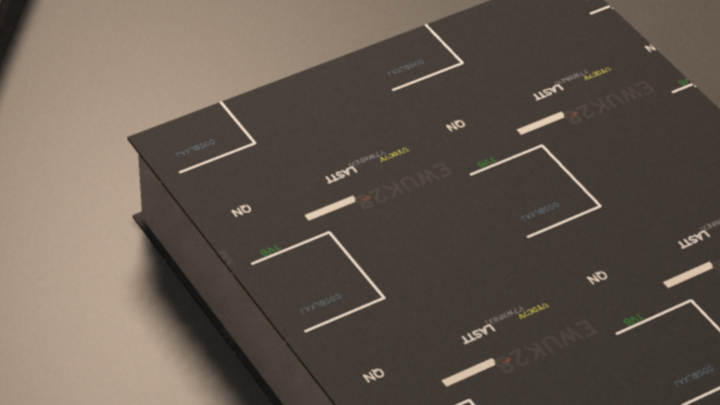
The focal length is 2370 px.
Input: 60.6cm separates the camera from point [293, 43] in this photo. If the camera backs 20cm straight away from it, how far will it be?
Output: Going by the figure you gave, it's 80.6cm.
